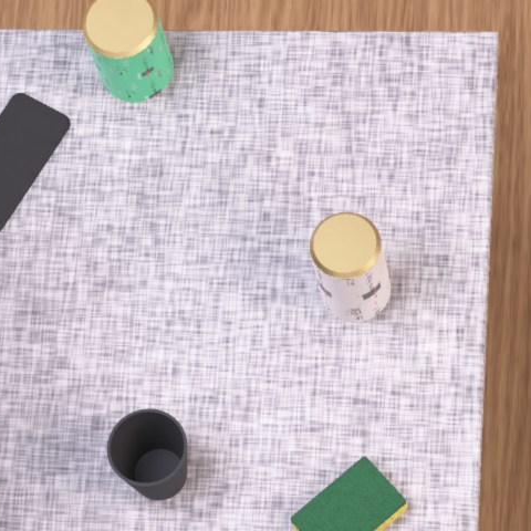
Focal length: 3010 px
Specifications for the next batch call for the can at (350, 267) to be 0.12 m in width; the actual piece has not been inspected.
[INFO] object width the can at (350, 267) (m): 0.06
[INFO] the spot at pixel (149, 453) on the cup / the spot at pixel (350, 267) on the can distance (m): 0.27
